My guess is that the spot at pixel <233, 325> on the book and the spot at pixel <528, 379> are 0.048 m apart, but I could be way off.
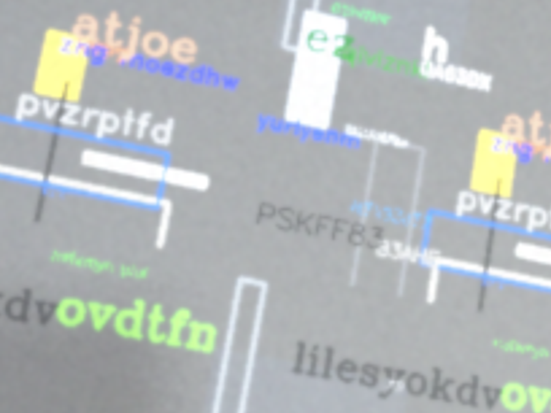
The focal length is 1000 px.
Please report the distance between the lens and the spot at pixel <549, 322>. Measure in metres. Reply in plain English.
The spot at pixel <549, 322> sits about 0.17 m away.
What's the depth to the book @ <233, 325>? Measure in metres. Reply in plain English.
About 0.161 m from the camera.
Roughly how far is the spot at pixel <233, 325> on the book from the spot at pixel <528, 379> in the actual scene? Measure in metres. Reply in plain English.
About 0.051 m apart.
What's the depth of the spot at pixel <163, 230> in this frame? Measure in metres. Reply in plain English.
Looks like 0.162 m.
